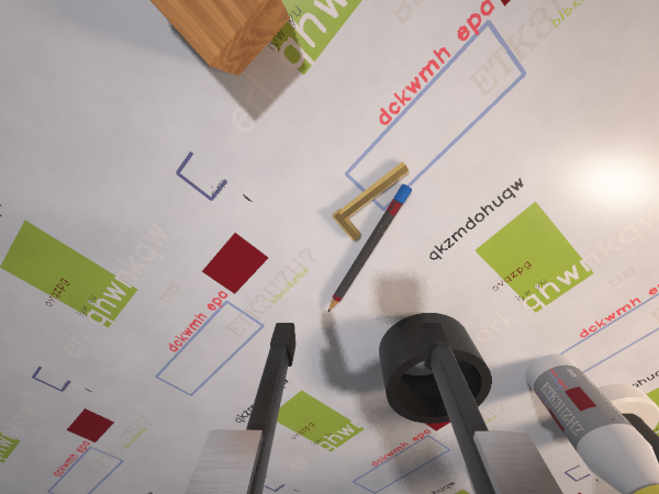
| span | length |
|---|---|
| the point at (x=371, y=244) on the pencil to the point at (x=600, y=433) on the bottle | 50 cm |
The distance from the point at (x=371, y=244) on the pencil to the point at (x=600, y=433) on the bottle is 50 cm.
